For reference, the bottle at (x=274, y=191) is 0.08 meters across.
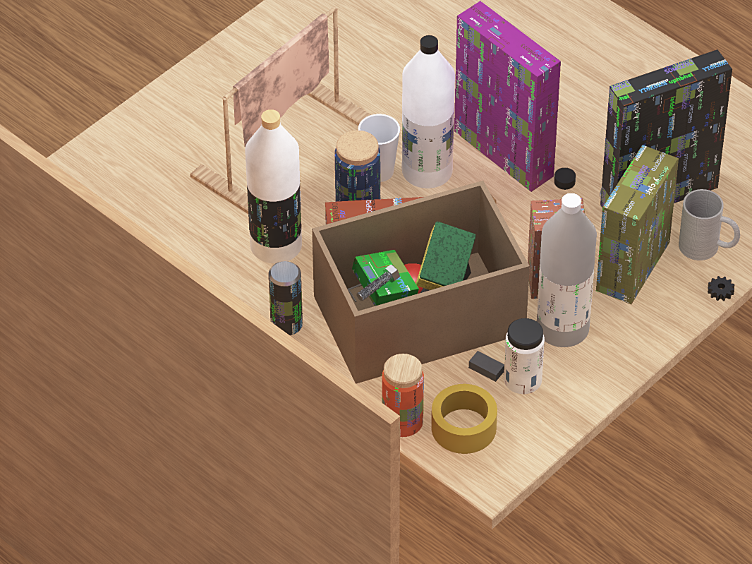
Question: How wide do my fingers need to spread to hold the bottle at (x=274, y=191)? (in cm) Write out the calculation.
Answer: Physical size = 8.0 cm, as given
No estimate is needed, so the answer is 8.0 cm.
